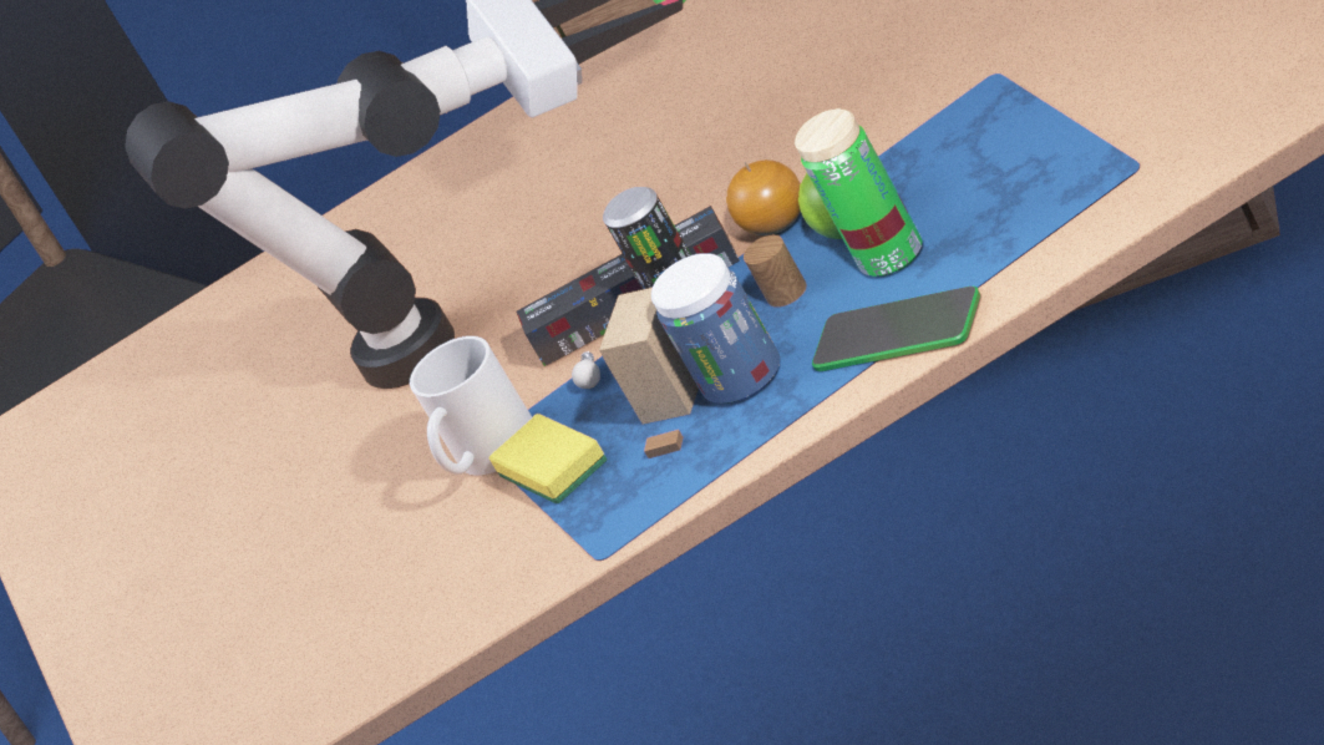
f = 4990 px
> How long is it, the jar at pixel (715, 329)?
approx. 0.13 metres
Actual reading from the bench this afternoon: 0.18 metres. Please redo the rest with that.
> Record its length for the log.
0.18 metres
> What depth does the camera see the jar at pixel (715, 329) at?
approx. 5.86 metres
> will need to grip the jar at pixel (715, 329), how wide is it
approx. 0.1 metres
